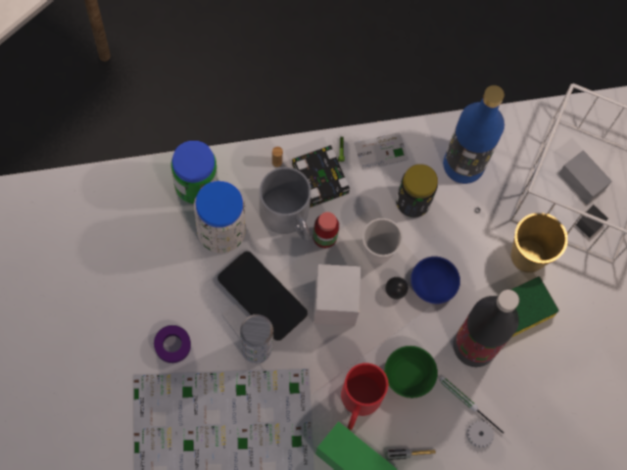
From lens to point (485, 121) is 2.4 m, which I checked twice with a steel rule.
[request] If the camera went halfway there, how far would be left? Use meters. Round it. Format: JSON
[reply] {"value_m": 1.2}
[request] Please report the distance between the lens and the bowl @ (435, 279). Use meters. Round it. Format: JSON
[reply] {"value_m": 2.6}
